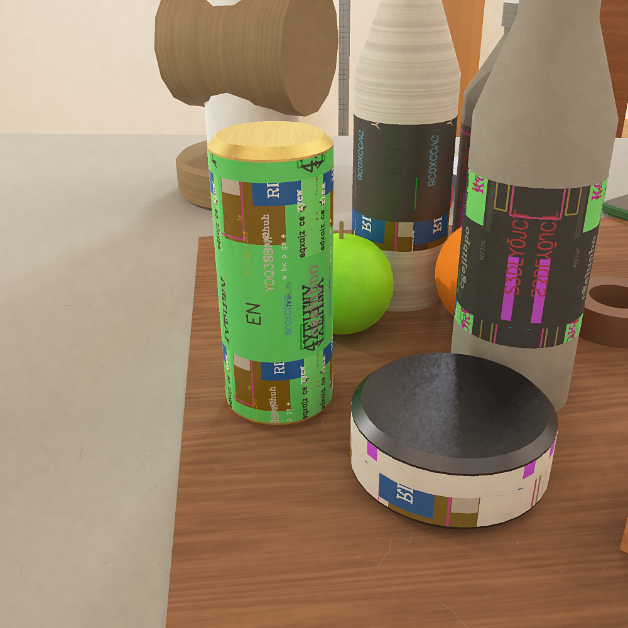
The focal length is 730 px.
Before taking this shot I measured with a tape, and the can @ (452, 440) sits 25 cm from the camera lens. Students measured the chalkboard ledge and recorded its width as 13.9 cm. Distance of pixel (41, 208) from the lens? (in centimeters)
56.5 cm.
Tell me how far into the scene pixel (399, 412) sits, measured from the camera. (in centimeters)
That's 26.5 cm.
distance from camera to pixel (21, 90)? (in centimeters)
Depth: 284.2 cm.
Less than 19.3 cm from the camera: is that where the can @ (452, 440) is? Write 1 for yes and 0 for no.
0
